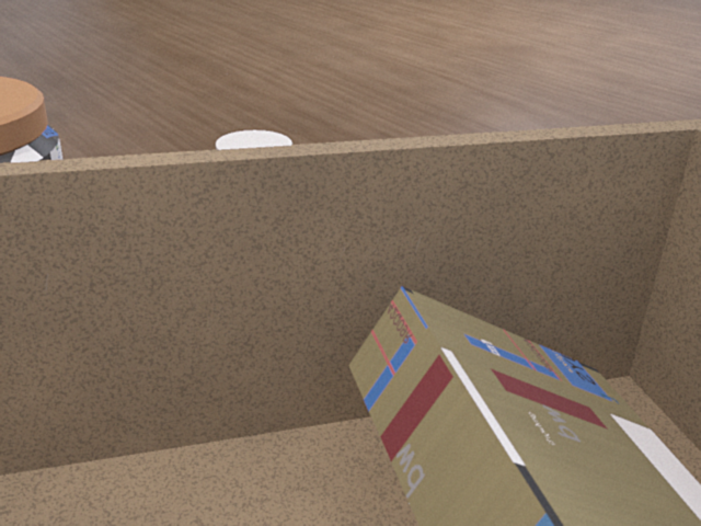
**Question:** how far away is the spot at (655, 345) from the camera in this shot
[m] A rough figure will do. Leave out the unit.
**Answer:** 0.32

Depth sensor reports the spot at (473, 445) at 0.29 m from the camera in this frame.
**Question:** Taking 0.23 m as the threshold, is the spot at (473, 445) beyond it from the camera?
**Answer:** Yes

